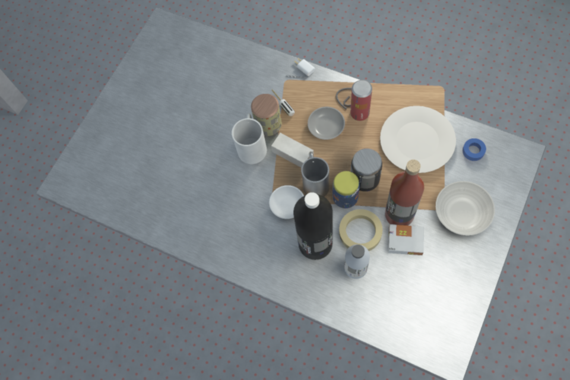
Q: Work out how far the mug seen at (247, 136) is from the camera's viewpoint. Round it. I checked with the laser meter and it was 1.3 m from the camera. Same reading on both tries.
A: 1.3 m.
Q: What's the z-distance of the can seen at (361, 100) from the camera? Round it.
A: About 1.2 m.
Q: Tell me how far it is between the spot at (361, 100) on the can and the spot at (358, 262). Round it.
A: About 0.3 m.
